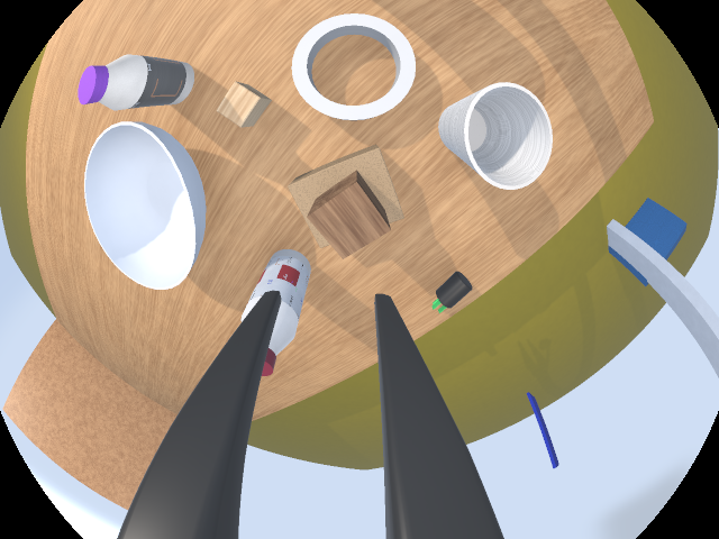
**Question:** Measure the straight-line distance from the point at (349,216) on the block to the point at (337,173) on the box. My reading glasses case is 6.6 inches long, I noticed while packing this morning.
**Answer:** 1.9 inches.

